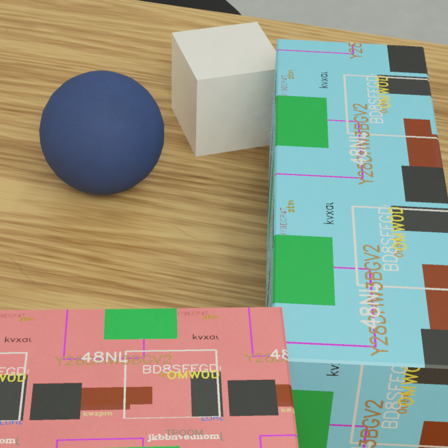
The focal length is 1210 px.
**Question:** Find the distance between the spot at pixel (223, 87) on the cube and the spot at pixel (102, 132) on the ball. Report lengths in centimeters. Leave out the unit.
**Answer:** 7.3

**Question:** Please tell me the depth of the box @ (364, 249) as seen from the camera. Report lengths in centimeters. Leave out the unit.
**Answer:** 43.8

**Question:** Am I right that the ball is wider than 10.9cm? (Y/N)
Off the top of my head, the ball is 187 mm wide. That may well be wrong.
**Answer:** N

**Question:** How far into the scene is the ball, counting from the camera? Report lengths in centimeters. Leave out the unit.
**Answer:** 52.5

